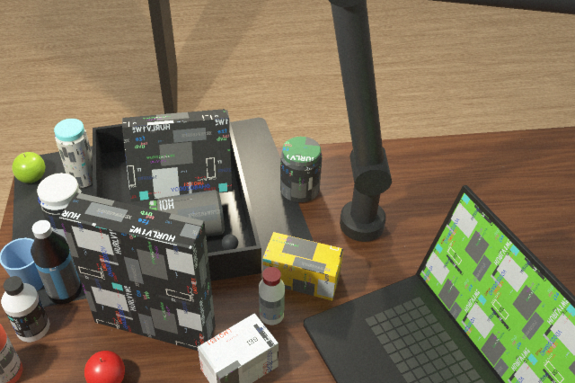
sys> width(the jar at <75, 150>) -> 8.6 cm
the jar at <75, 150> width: 8.6 cm.
